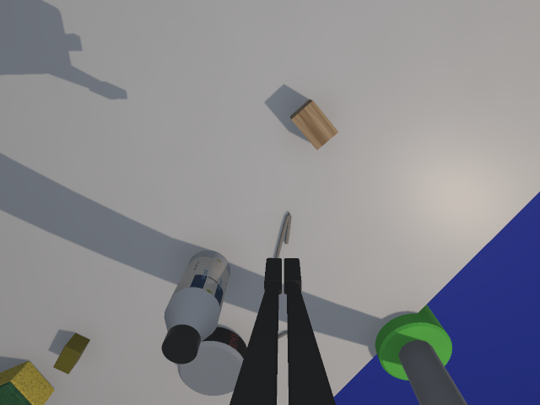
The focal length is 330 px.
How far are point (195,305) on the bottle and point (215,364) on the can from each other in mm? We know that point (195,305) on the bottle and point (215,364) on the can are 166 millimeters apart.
166

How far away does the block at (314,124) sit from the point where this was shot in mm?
354

